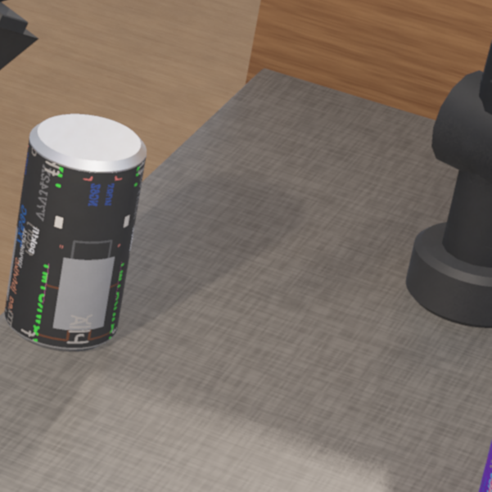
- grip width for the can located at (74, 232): 0.06 m
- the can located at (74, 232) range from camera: 1.4 m
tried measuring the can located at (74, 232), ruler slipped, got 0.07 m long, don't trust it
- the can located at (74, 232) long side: 0.13 m
